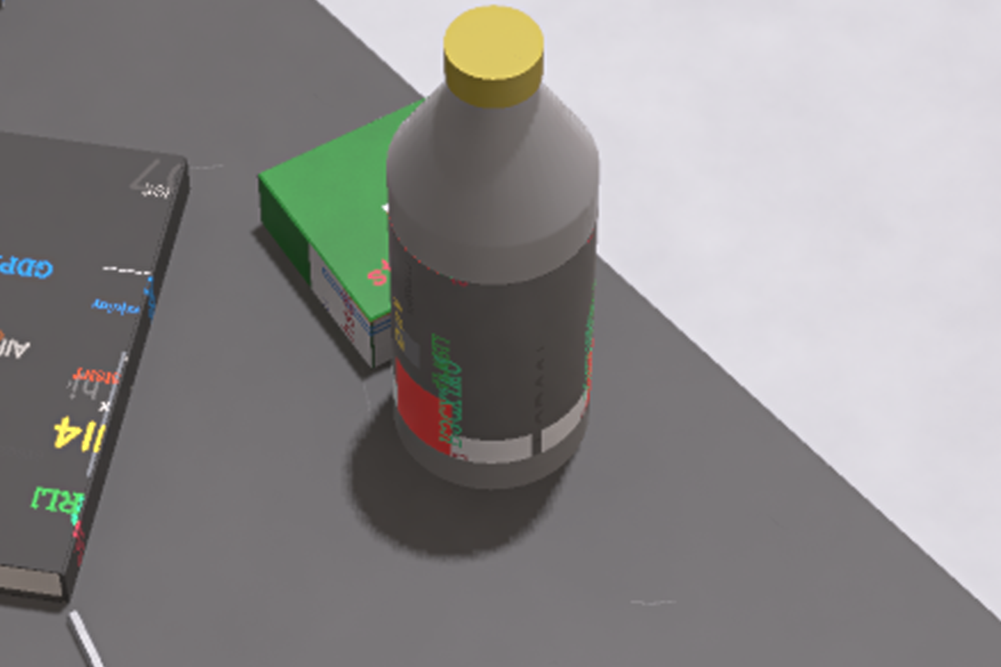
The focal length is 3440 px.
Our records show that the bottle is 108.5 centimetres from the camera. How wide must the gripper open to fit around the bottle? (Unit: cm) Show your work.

Depth ~ 108.5 cm (your figure)
Endpoints: (389, 246), (595, 246)
Apparent span = 595 - 389 = 206 px
Real span = depth * apparent span / focal length = 108.5 * 206 / 3440 = 6.5 cm
